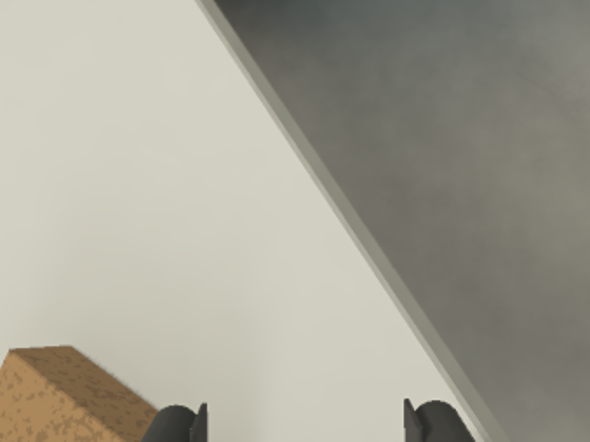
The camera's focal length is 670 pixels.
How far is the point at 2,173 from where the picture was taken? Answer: 35.3 cm
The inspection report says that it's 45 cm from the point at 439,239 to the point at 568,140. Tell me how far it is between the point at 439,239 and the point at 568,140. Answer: 45 cm
